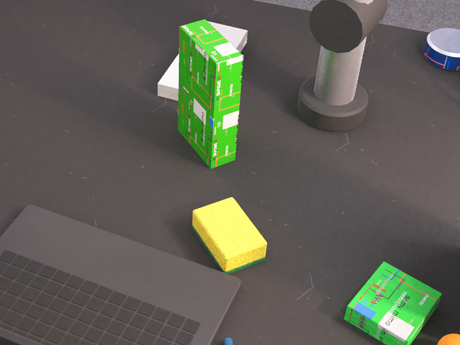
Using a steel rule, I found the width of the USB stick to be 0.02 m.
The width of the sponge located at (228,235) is 0.07 m.
